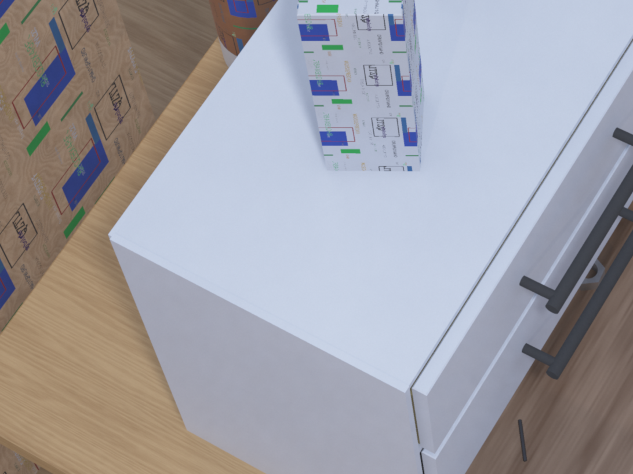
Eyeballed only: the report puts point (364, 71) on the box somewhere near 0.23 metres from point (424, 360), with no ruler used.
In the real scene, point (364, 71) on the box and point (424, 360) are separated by 0.2 metres, point to point.
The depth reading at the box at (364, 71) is 1.35 metres.
